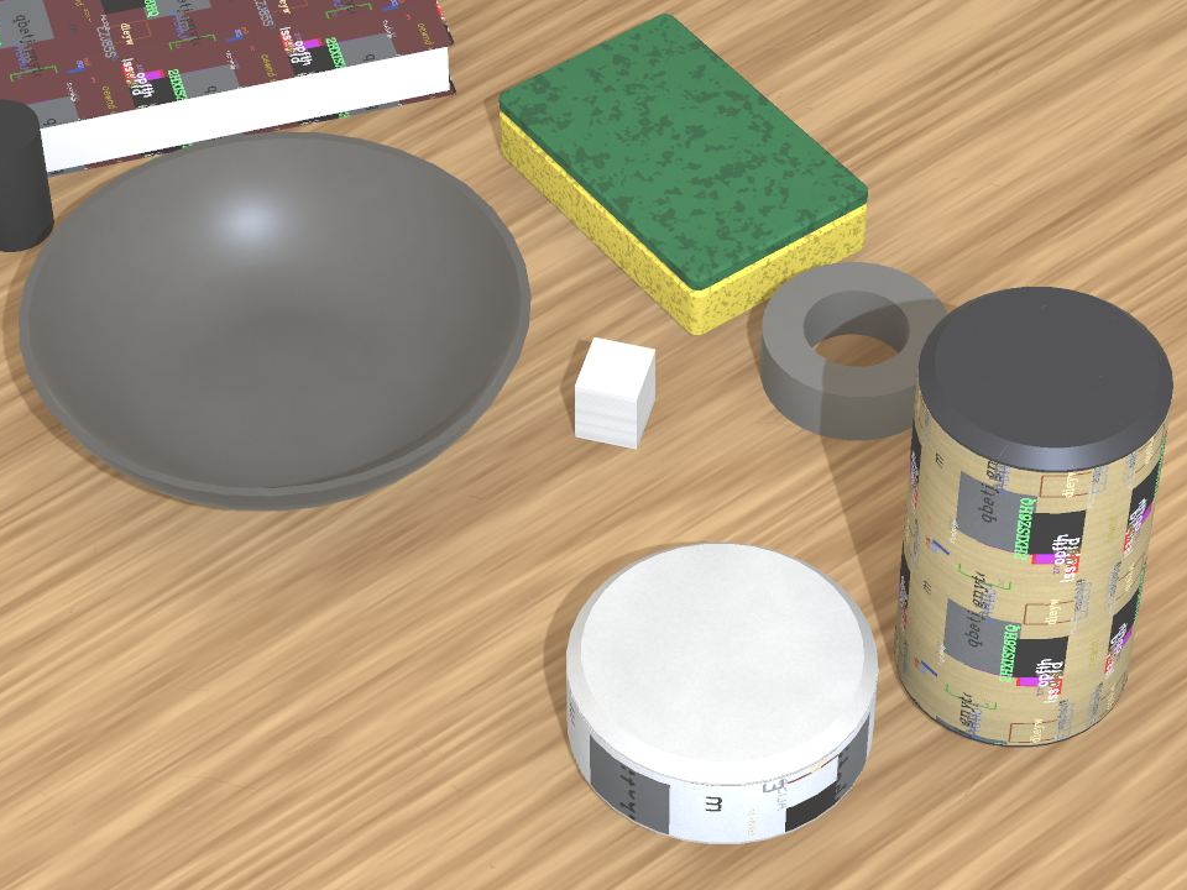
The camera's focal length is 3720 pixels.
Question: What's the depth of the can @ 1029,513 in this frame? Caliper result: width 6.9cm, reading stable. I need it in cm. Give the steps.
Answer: Physical size ≈ 6.9 cm (your figure)
Edge pixels: (906, 499), (1150, 534)
Size in the image = √((1150 − 906)² + (534 − 499)²) = 246 px
Depth = focal length × physical size ÷ size in the image = 3720 × 6.9 ÷ 246 = 104.3 cm
